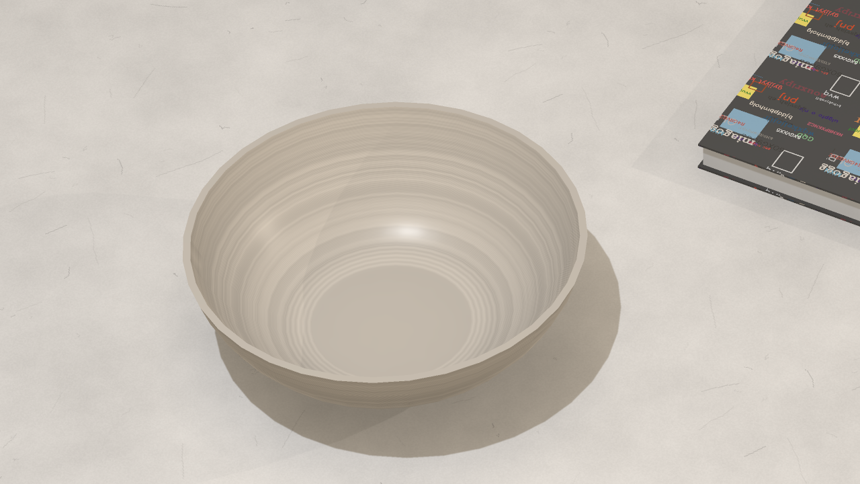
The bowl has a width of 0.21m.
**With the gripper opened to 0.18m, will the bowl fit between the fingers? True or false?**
False.

